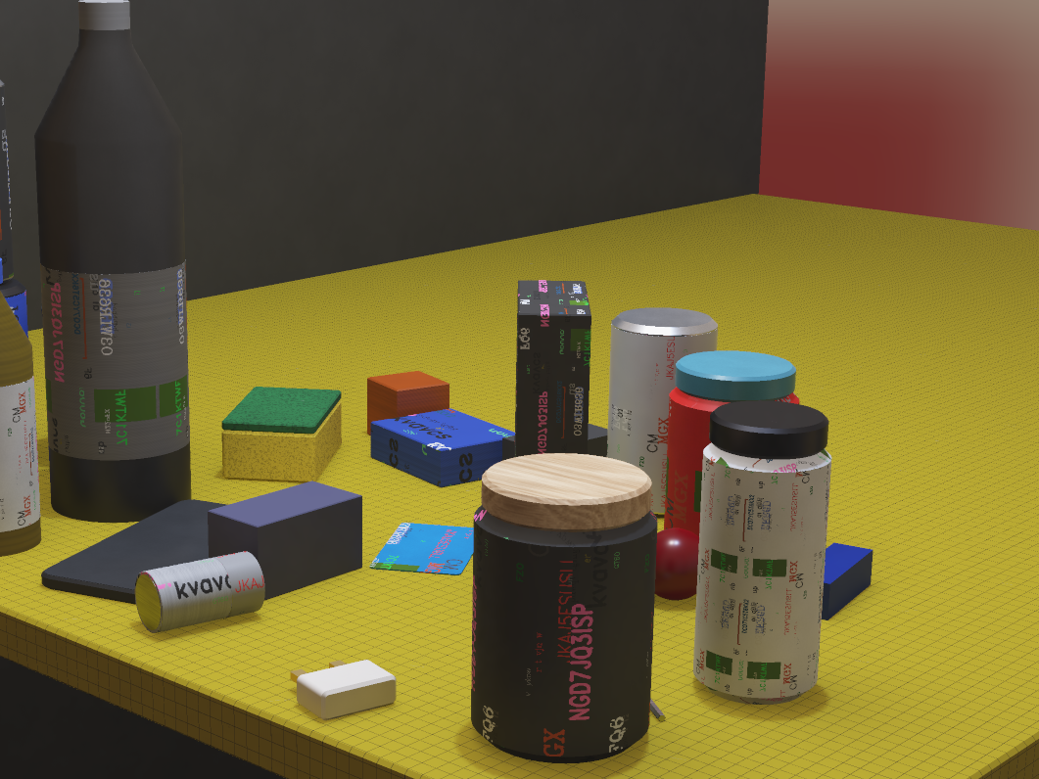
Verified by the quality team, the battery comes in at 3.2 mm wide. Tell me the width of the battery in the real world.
About 3.2 centimeters, going by the photo. Is 3.2 mm a typo?
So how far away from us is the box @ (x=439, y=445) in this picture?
Approx. 130.7 centimeters.
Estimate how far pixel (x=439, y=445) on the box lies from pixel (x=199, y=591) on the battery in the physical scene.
Approx. 30 centimeters.
